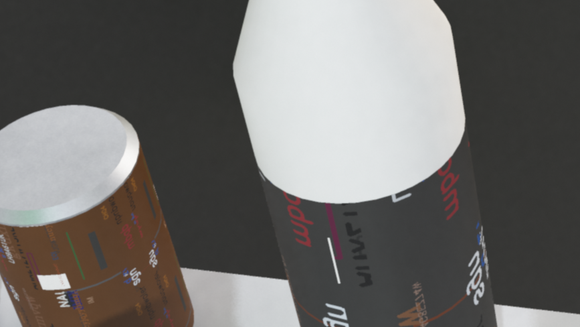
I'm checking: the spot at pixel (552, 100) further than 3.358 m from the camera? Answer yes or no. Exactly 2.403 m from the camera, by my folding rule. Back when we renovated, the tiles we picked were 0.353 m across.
no

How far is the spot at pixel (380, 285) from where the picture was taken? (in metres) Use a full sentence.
The depth of the spot at pixel (380, 285) is 0.657 m.

